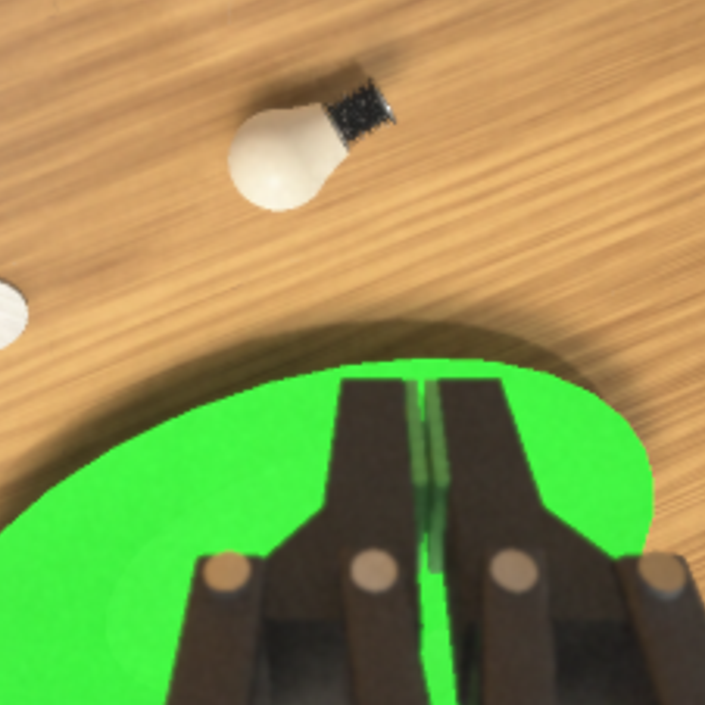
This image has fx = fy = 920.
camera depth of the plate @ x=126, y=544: 26.9 cm
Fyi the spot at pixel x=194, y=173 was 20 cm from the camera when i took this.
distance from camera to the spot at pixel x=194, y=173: 20 cm
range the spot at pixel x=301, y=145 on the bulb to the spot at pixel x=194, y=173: 3.1 cm
